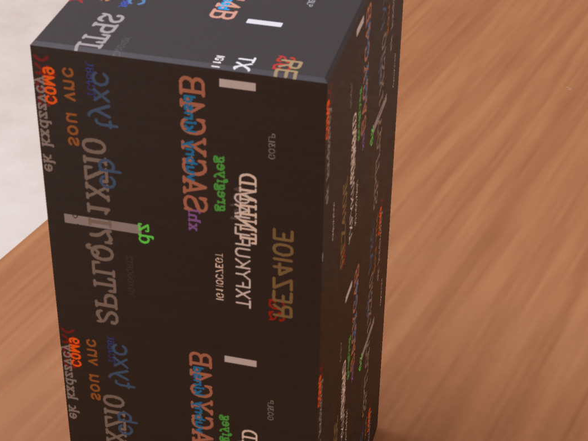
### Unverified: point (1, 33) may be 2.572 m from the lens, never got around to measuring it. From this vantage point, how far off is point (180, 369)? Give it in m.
0.345

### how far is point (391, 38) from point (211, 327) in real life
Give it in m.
0.092

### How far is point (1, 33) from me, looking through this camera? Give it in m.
2.224

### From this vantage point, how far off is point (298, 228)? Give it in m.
0.313

